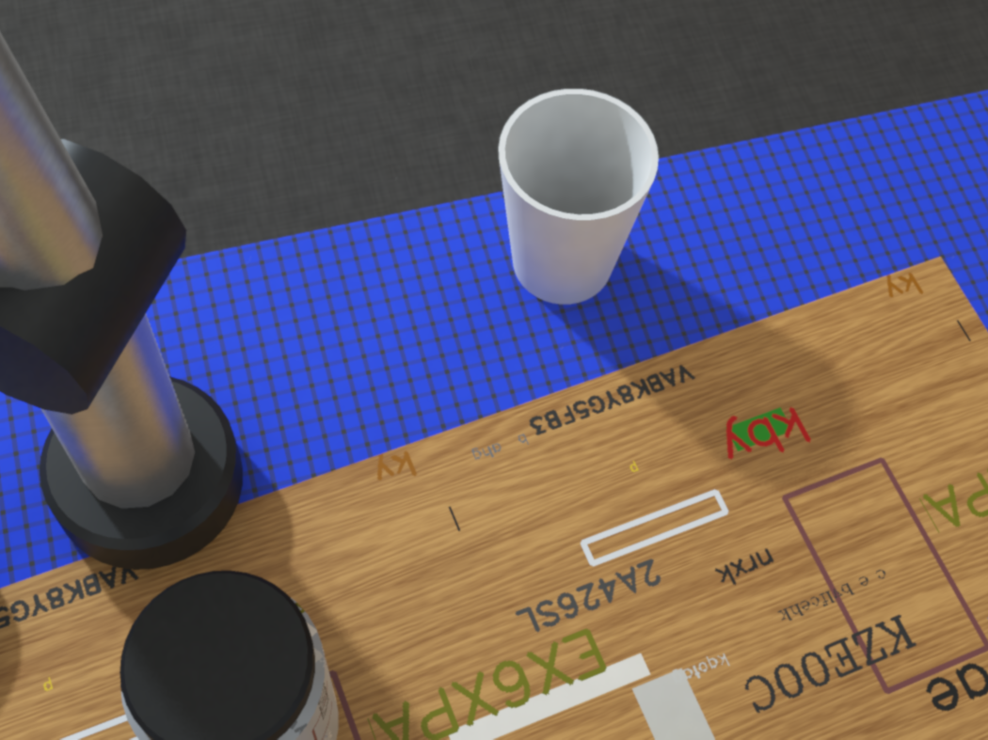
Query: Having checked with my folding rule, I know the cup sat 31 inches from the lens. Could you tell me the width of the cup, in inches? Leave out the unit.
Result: 3
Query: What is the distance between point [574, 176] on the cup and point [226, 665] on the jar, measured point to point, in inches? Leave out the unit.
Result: 13.7
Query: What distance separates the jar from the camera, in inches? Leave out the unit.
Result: 22.4
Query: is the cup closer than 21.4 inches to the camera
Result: Nope.
